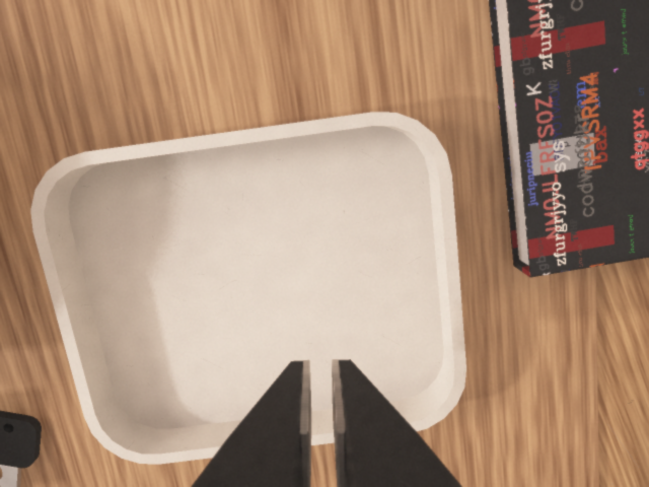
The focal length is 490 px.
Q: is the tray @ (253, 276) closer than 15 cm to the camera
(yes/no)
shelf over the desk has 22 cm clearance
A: No
